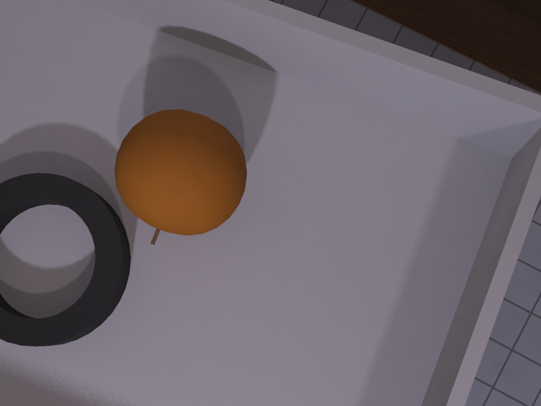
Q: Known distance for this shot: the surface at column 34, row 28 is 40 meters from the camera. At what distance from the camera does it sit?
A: About 0.646 meters, going by the photo. Is 40 meters a typo?
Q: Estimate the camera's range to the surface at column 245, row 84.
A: 0.629 meters
